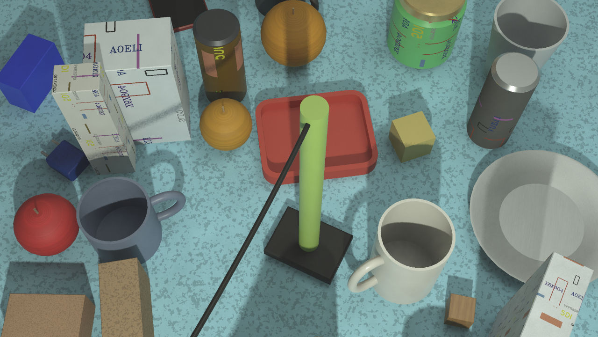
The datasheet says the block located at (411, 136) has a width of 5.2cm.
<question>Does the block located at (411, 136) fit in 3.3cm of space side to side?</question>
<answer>No</answer>
